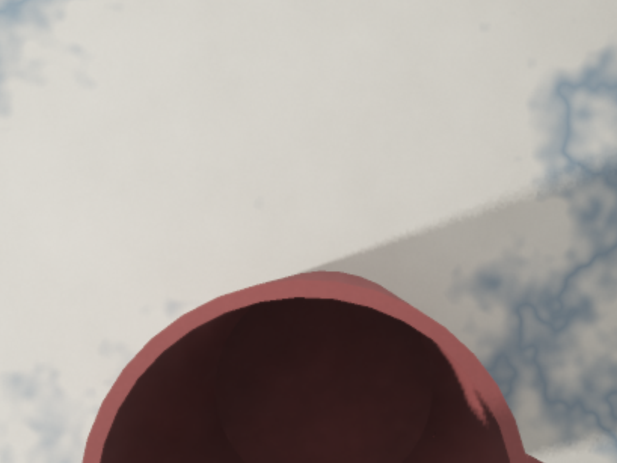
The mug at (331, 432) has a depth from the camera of 19.4 centimetres.
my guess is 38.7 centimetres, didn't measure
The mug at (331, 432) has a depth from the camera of 19.4 centimetres.
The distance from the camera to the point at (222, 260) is 20.3 centimetres.
